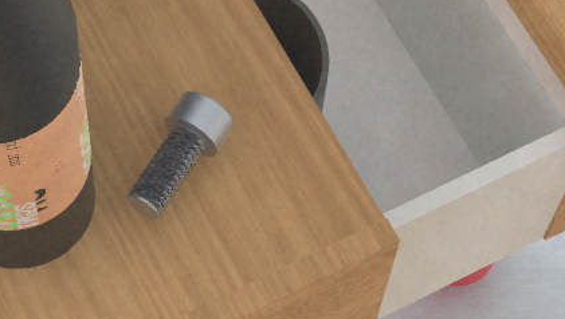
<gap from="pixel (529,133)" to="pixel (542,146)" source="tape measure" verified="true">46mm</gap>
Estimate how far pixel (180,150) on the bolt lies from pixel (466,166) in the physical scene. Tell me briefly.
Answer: Pixel (180,150) on the bolt and pixel (466,166) are 223mm apart.
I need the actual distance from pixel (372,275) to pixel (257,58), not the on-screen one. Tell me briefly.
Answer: Measured in 3D, the distance from pixel (372,275) to pixel (257,58) is 93mm.
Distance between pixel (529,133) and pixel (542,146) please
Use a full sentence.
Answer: The vector from pixel (529,133) to pixel (542,146) has a length of 46mm.
